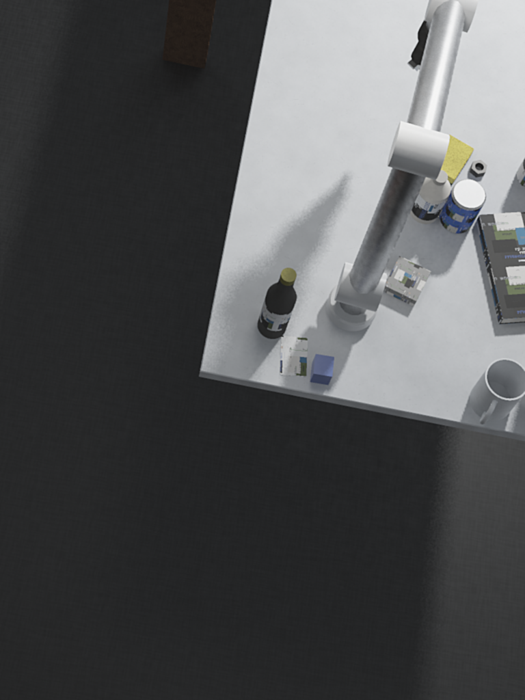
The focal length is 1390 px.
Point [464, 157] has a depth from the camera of 3.01 meters.
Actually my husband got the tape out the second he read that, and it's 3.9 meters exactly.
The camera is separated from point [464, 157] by 3.9 meters.
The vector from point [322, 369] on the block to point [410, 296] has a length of 0.34 meters.
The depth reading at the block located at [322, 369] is 3.55 meters.
